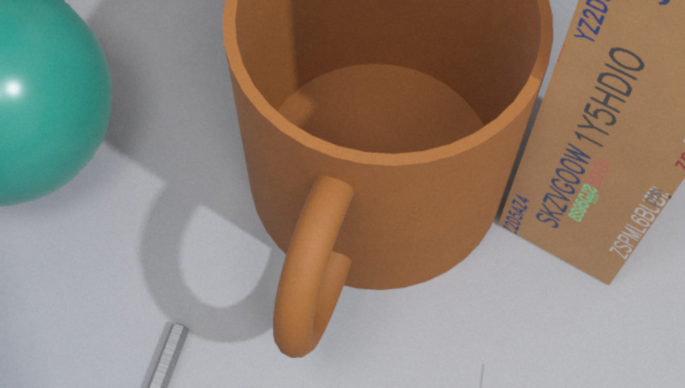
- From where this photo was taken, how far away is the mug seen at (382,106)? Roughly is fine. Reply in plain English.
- The mug seen at (382,106) is at a depth of 33 cm.
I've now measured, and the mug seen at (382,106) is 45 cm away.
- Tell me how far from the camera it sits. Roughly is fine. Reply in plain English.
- The z-distance from the camera to the mug seen at (382,106) is 45 cm.
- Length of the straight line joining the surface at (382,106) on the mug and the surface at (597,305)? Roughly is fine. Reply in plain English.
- Measured point to point, the surface at (382,106) on the mug and the surface at (597,305) are 12 cm apart.
